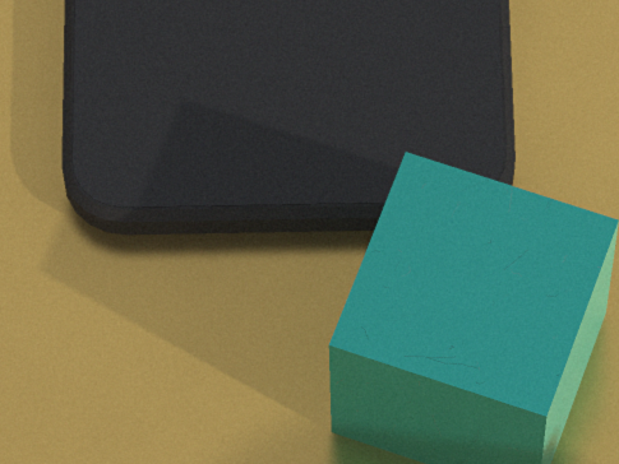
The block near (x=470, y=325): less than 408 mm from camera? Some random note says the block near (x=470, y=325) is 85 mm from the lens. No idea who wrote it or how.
no
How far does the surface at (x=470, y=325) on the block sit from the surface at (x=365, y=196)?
48 mm
